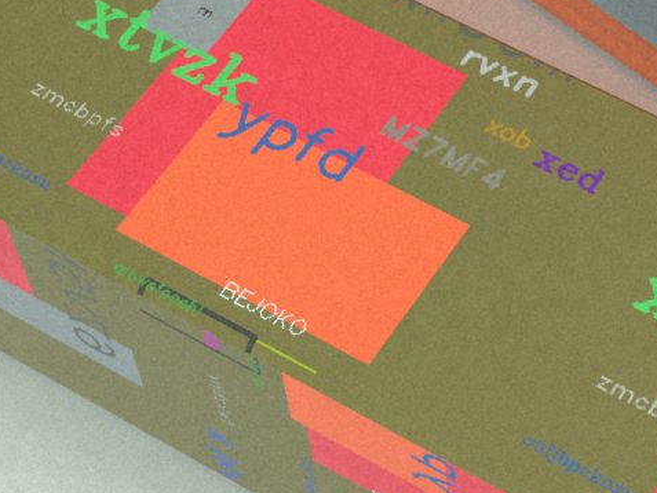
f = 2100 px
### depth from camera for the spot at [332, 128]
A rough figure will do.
0.22 m

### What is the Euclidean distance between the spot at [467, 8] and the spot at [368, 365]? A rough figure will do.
0.08 m

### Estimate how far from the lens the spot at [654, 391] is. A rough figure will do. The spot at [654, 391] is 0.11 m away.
0.11 m

